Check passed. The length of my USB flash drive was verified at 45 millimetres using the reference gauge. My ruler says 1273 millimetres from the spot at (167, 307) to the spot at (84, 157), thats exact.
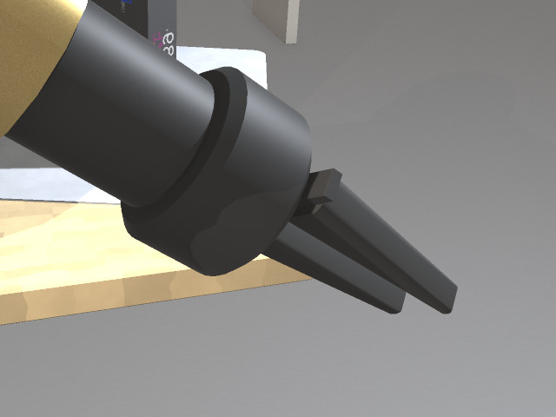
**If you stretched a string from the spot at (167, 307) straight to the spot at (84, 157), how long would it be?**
It's 1273 millimetres.

